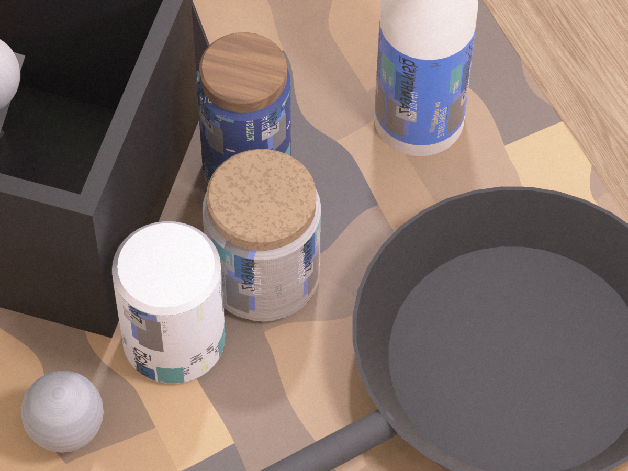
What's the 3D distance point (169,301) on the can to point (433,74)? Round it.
about 0.3 m
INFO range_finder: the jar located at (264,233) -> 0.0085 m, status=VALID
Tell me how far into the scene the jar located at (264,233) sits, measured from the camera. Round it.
It looks closer to 1.4 m, so I'd double-check that 0.0085 m.
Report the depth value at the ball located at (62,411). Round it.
about 1.4 m
